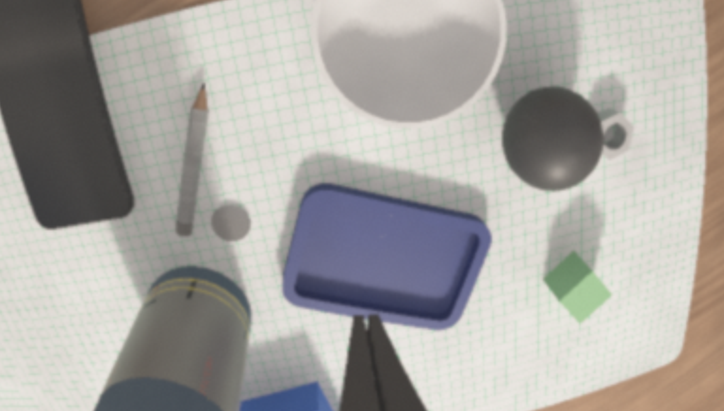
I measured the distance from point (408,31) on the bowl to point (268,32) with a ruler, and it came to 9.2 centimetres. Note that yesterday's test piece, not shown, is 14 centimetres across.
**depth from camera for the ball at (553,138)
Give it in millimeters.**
312 millimeters from the camera.

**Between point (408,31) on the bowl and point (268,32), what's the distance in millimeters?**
Based on your figure, 92 millimeters.

